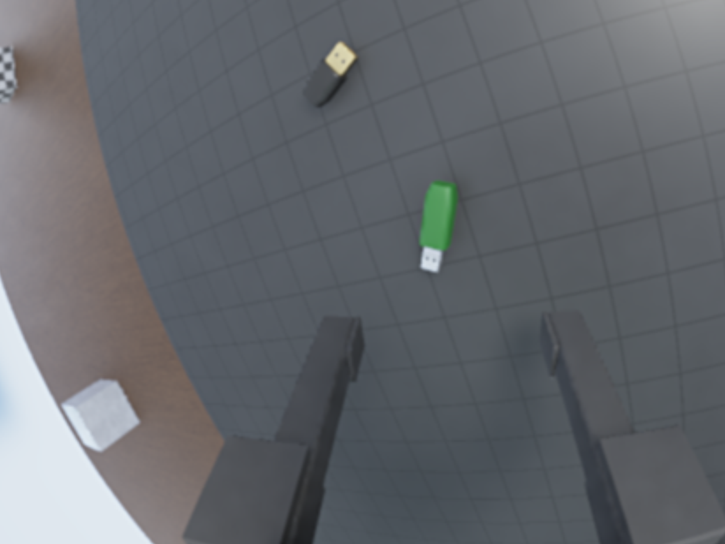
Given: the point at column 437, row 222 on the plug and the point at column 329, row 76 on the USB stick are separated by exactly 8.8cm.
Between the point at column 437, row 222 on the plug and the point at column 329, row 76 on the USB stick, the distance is 8.8cm.
